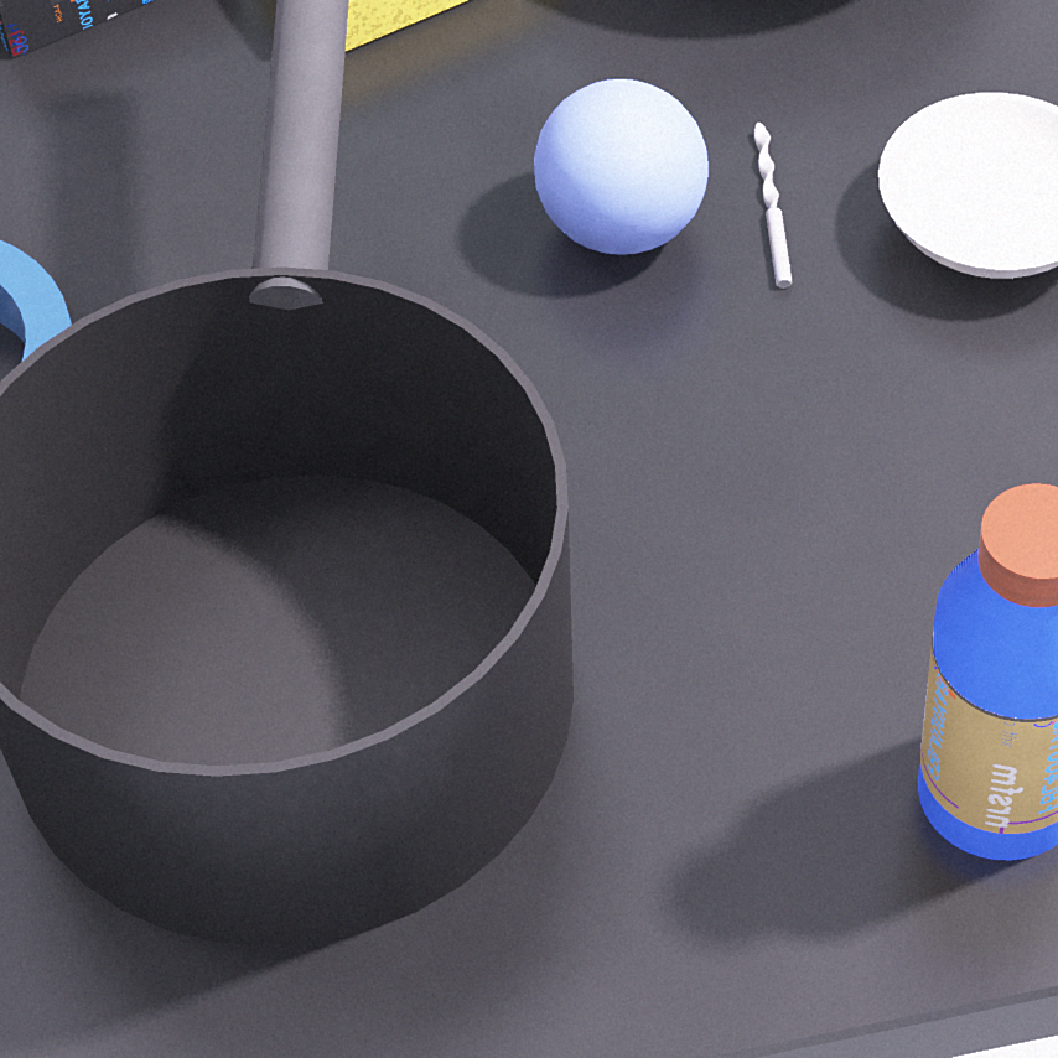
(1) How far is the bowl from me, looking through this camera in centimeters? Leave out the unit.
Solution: 97.7
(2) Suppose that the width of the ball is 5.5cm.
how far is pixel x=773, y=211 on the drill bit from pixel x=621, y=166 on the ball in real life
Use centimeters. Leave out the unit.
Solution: 6.9
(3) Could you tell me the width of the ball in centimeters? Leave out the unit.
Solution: 5.5
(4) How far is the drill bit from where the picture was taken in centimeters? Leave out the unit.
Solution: 96.2
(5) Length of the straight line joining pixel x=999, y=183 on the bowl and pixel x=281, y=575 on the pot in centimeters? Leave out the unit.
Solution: 27.7
